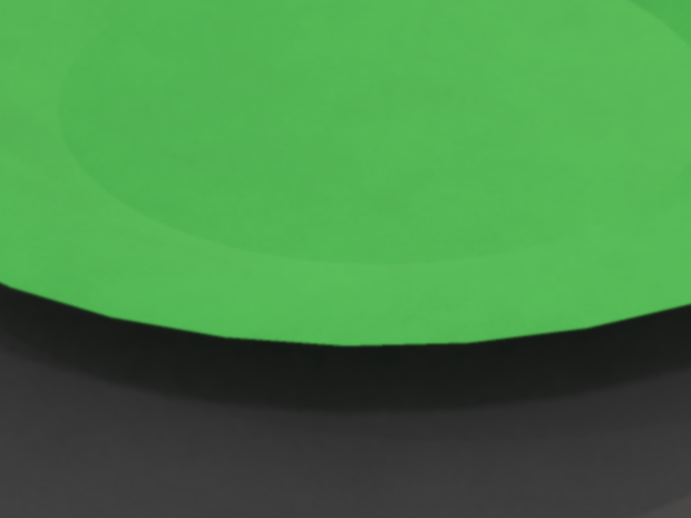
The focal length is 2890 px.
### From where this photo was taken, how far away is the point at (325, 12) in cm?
48.5 cm

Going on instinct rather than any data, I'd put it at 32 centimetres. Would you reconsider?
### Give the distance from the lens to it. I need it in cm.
48.5 cm

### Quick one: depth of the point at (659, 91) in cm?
46 cm

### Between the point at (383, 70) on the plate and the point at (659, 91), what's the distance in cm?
4.5 cm

